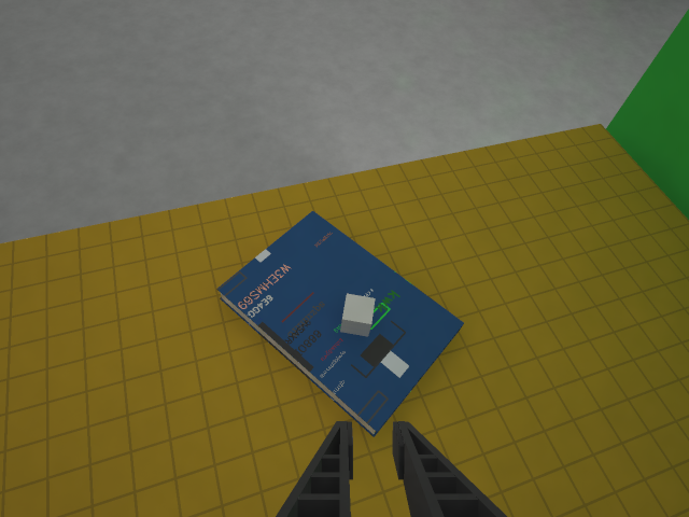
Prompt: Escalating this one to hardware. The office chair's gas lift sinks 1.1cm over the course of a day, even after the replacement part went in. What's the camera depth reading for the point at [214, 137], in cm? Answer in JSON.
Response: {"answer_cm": 163.3}

